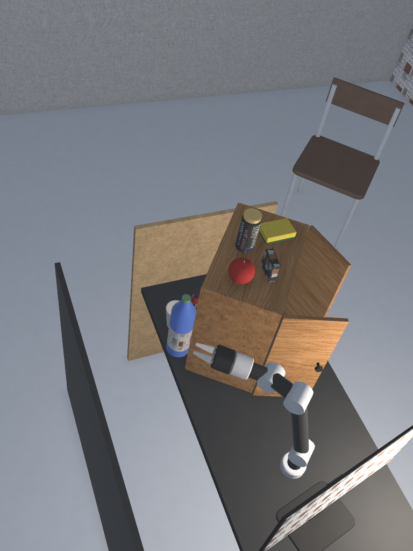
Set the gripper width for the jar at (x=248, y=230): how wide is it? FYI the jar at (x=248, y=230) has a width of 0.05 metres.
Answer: 0.05 metres
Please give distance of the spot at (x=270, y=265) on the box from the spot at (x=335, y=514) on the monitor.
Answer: Straight line: 0.7 metres.
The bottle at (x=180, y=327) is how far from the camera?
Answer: 1.74 metres from the camera.
